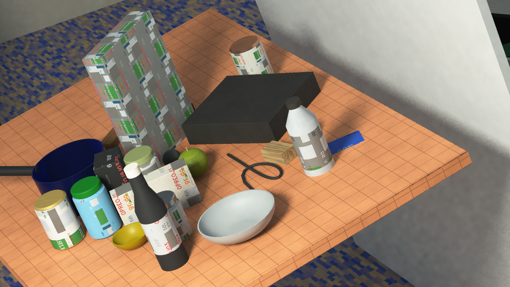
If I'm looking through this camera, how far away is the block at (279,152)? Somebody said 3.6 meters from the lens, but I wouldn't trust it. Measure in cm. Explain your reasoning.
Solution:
Actual size ≈ 7.8 cm
Edges: (261, 149), (296, 156)
Size in pixels = √((296 − 261)² + (156 − 149)²) = 36 px
Focal length ≈ 1890 px
Depth = focal length × actual size ÷ size in pixels = 1890 × 7.8 ÷ 36 = 409.5 cm
